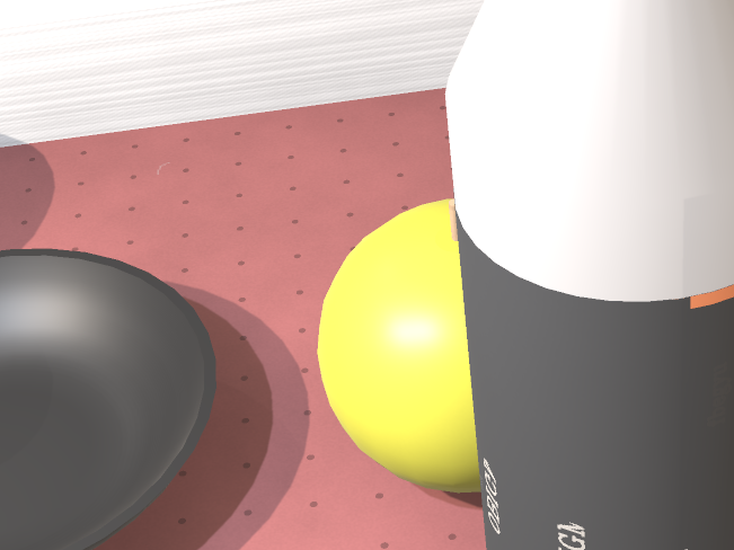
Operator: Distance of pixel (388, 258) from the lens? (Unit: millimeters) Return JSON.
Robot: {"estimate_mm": 405}
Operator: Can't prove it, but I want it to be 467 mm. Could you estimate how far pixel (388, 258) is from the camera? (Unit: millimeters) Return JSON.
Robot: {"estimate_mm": 405}
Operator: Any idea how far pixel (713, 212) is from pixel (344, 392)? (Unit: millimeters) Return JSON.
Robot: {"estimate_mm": 144}
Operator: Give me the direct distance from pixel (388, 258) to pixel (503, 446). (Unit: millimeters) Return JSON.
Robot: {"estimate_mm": 82}
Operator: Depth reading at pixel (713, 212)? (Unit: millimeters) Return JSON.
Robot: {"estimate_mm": 281}
